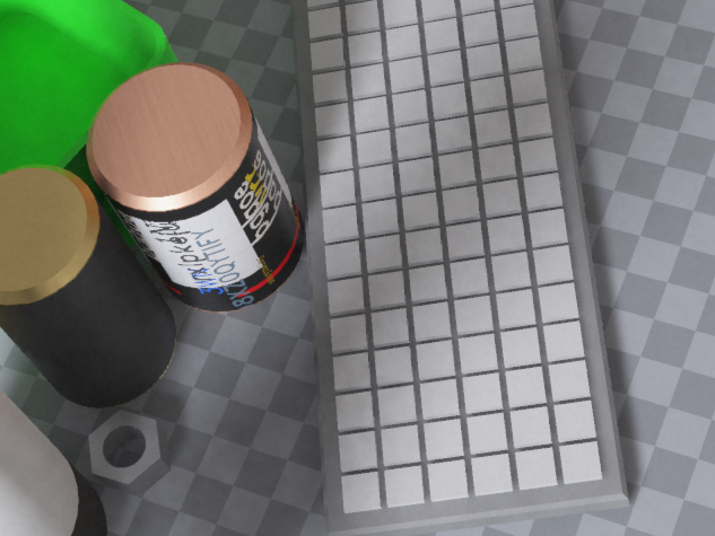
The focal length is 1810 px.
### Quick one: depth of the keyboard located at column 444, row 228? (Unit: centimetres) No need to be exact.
83

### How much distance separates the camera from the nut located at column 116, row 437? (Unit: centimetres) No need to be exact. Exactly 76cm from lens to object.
76

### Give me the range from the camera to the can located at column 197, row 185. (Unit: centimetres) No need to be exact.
70

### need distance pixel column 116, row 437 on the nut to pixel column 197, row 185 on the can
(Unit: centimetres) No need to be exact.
13

